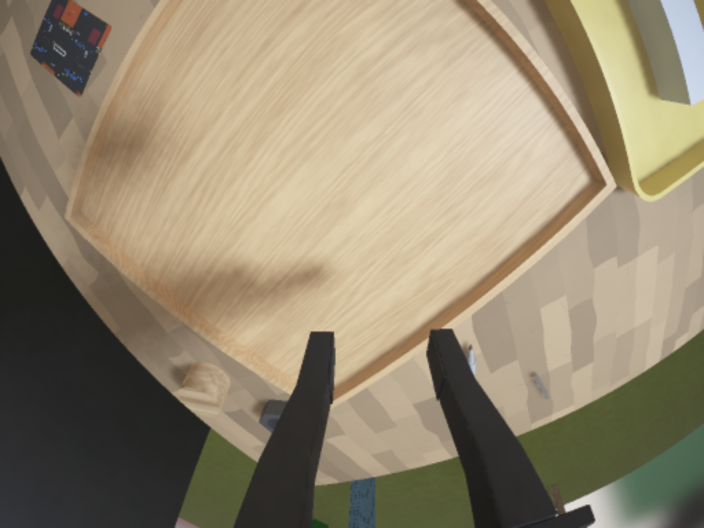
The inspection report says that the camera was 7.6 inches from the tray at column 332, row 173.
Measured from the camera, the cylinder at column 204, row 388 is 10.3 inches away.
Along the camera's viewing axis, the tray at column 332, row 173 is 7.6 inches out.
